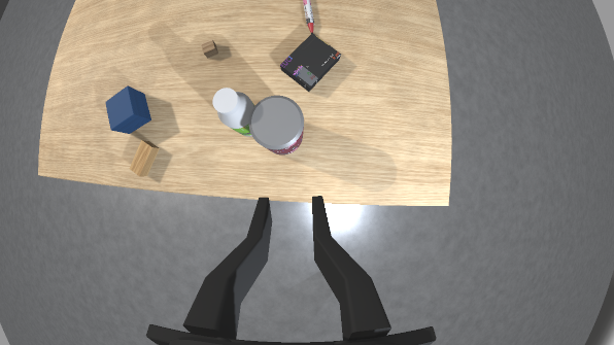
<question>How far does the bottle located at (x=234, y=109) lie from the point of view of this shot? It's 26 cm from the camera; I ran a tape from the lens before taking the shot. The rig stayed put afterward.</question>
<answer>26 cm.</answer>
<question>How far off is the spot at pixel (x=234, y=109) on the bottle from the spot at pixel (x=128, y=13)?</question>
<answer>46 cm.</answer>
